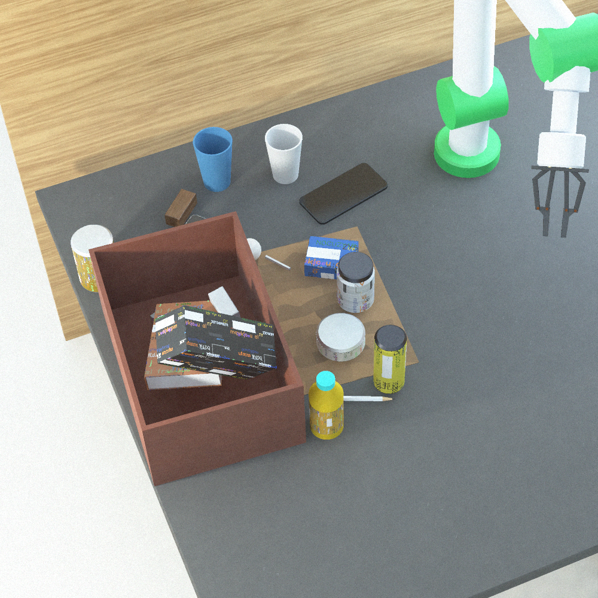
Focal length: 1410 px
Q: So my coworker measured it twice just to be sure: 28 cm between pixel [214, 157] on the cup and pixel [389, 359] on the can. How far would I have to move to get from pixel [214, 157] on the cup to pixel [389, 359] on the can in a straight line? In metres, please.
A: As the crow flies, pixel [214, 157] on the cup to pixel [389, 359] on the can is 0.28m.
